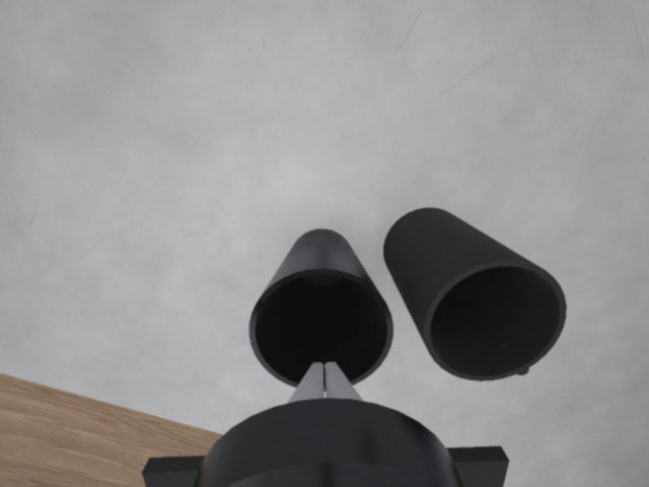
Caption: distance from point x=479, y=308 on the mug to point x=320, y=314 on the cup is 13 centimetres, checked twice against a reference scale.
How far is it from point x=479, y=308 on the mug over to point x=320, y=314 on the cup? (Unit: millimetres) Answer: 130 millimeters
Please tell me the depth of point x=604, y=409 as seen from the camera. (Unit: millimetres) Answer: 374 millimeters from the camera.
